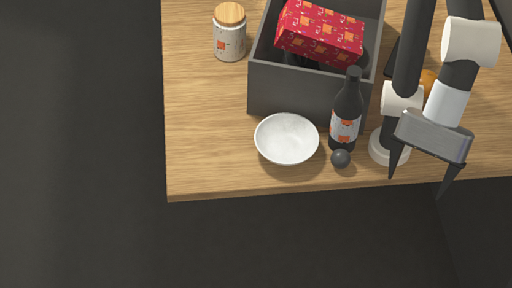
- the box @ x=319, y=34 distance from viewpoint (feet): 5.2
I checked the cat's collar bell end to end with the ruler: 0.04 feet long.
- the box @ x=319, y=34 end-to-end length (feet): 0.6
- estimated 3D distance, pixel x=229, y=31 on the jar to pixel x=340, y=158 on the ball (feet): 1.3
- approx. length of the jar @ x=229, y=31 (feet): 0.5
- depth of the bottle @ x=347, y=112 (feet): 5.1
